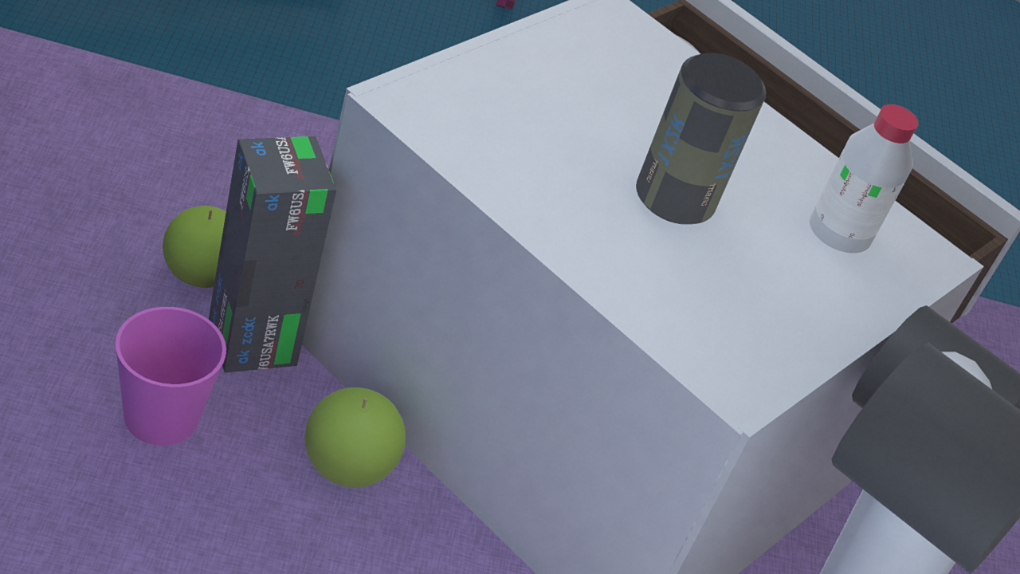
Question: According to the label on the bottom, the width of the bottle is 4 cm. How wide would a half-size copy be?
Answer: Going by the figure you gave, it's 2 cm.

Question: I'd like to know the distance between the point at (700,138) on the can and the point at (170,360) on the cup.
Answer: 37.5 cm

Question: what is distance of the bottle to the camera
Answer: It's 94.7 cm away.

